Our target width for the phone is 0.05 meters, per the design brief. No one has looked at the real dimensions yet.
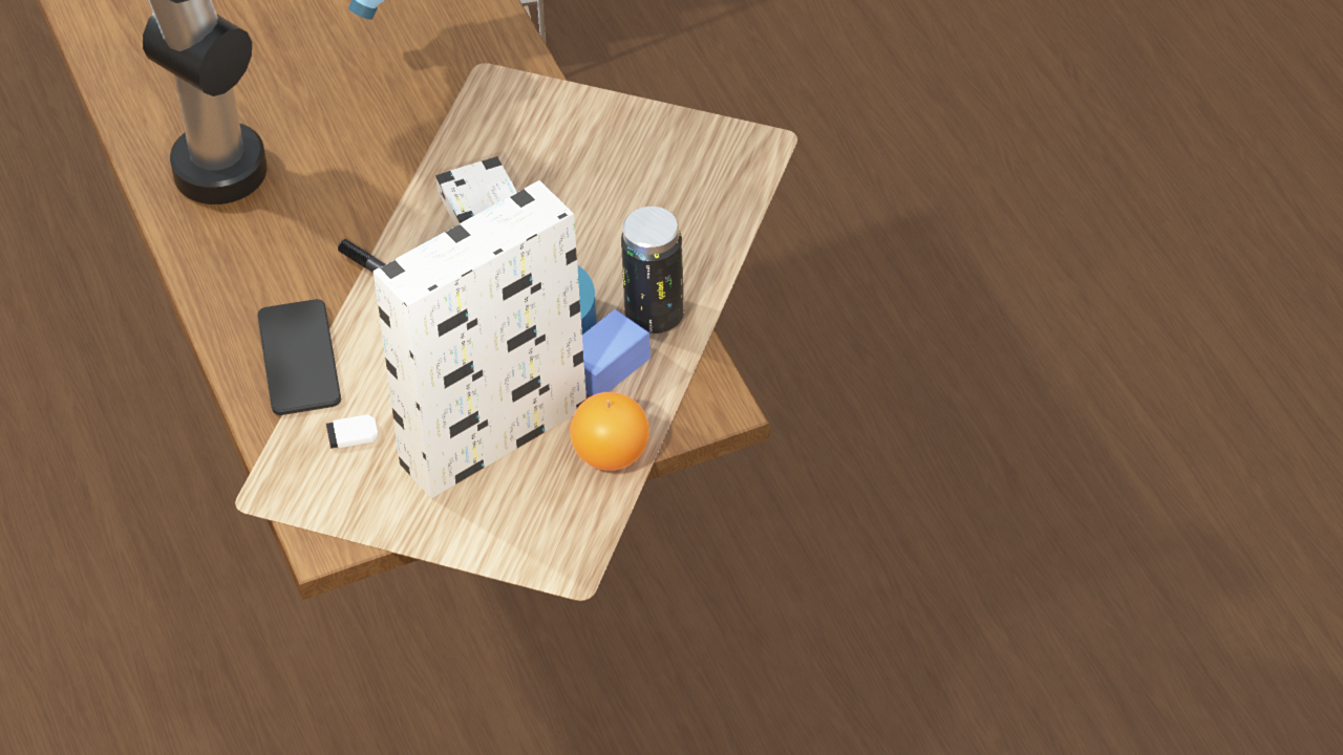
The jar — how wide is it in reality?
Approximately 0.06 meters
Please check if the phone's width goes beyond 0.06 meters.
Yep
